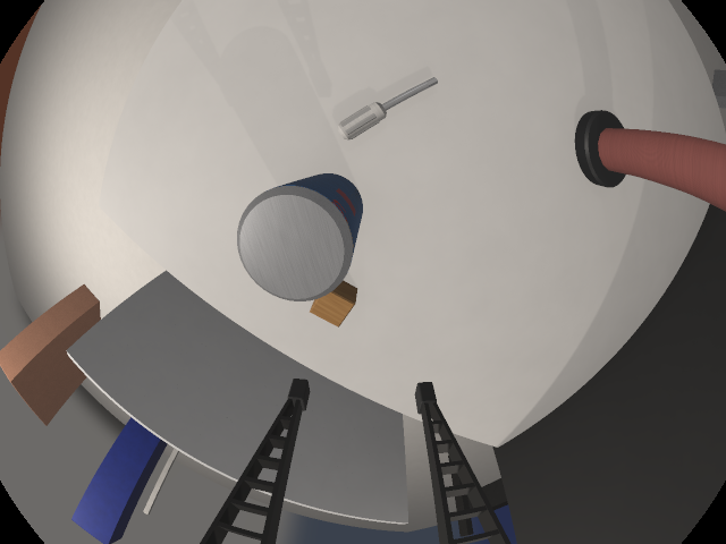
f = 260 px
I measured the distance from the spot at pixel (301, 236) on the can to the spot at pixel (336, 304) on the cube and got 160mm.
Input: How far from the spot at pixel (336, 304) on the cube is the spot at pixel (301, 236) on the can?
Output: 160mm
